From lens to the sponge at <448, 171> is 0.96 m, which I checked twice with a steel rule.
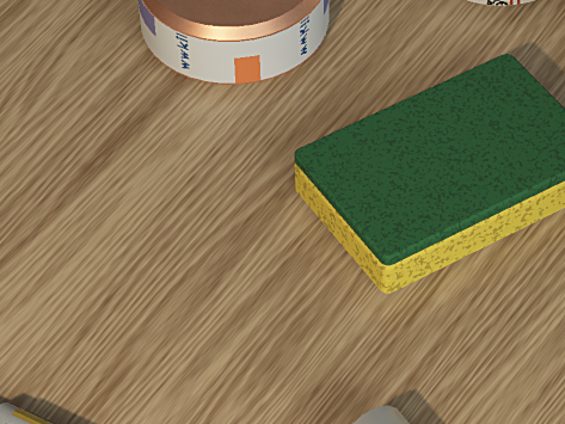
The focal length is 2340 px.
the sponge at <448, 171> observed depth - 0.96 m.
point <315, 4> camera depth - 1.019 m.
